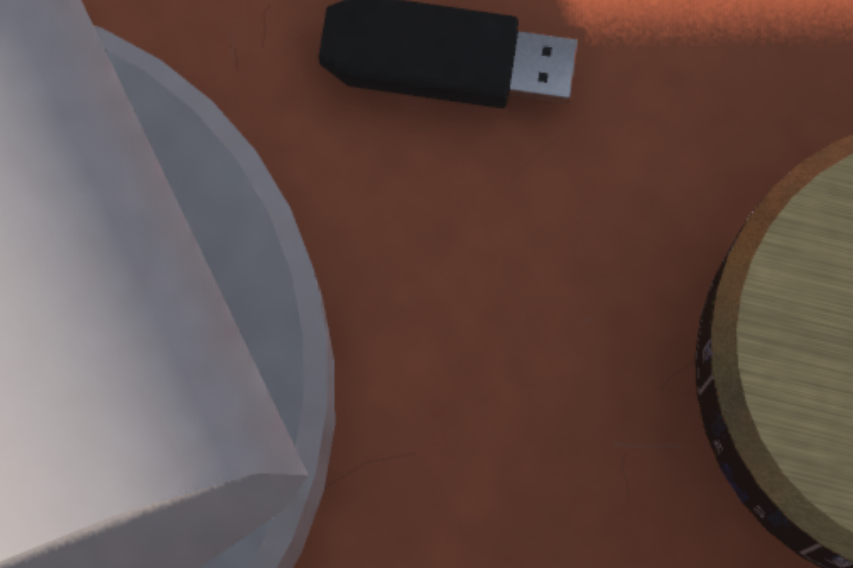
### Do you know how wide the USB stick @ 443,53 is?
18 mm

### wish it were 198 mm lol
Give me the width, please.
18 mm

